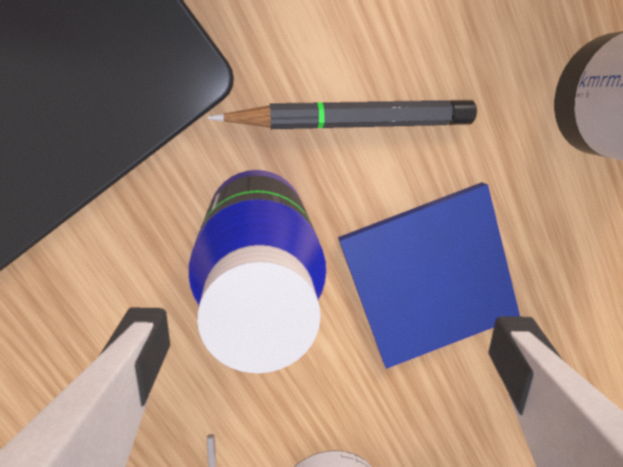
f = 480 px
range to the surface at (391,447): 25.9 cm
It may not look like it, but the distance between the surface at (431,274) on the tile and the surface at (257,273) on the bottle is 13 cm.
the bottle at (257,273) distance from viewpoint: 11.3 cm
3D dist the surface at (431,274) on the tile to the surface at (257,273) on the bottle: 13 cm
